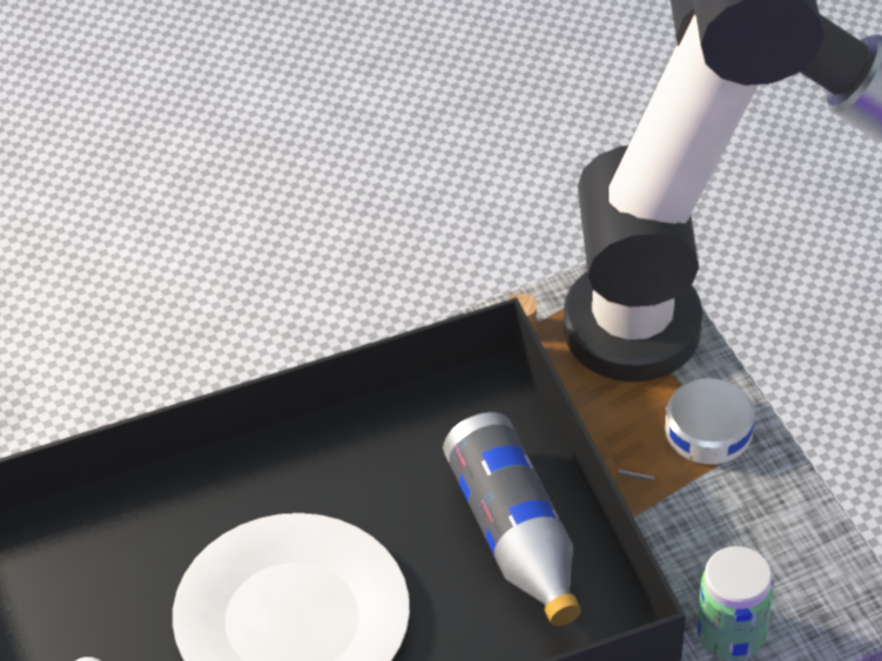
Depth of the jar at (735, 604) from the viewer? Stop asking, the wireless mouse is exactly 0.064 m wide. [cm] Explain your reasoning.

Physical size ≈ 6.3 cm
Opposite edges: (700, 599), (771, 608)
Size in pixels = √((771 - 700)² + (608 - 599)²) = 72 px
Focal length ≈ 2500 px
Depth = focal length · physical size / size in pixels = 2500 · 6.3 / 72 = 218.8 cm
